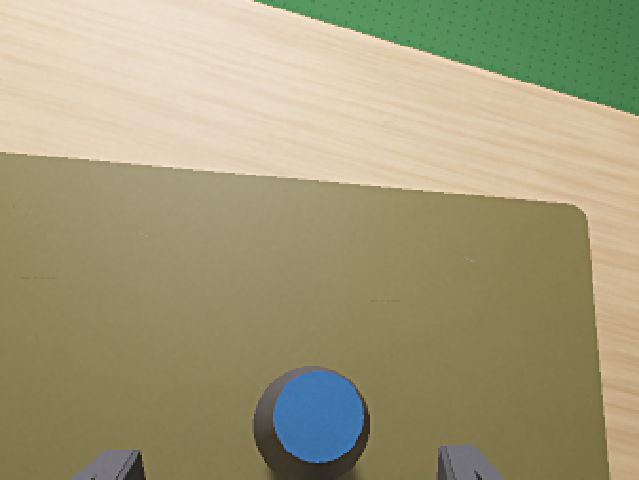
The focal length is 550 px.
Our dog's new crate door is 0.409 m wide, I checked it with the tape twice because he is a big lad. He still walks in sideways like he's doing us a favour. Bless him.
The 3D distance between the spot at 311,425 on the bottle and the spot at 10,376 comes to 0.213 m.
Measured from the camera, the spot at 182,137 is 0.374 m away.
